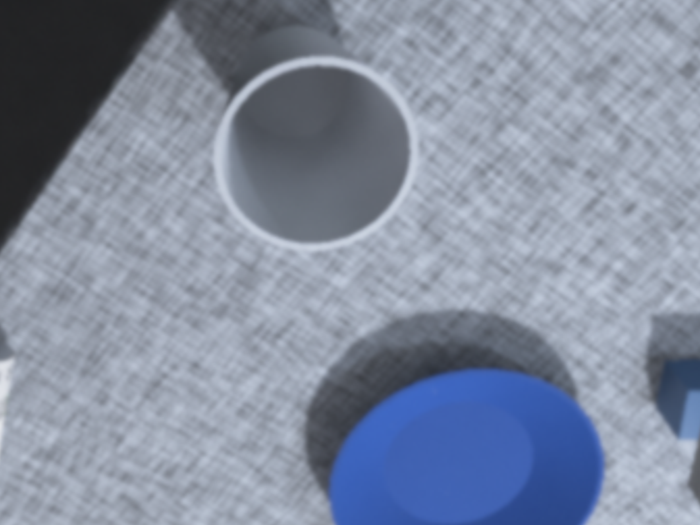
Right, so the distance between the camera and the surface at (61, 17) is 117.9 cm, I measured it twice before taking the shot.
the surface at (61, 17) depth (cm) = 117.9
